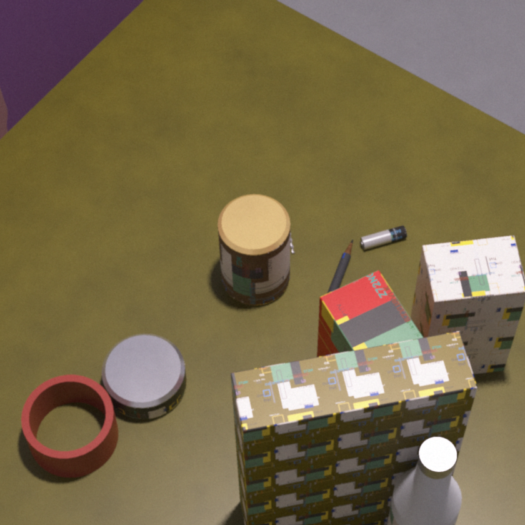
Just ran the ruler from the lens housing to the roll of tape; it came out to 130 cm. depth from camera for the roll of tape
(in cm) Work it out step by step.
Depth ≈ 130.0 cm (given)
Answer: 130.0 cm
